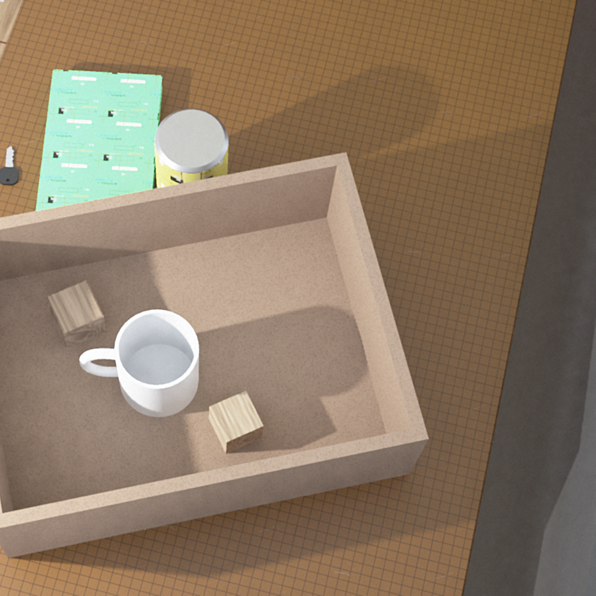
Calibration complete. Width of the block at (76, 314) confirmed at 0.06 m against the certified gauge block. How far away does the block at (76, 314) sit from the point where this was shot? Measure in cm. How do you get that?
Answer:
True size ~ 6.0 cm (as stated)
Edge pixels: (55, 322), (97, 304)
Apparent size = sqrt((97 - 55)**2 + (322 - 304)**2) = 46 px
Focal length ~ 1360 px
Depth = focal length * true size / apparent size = 1360 * 6.0 / 46 = 177.4 cm
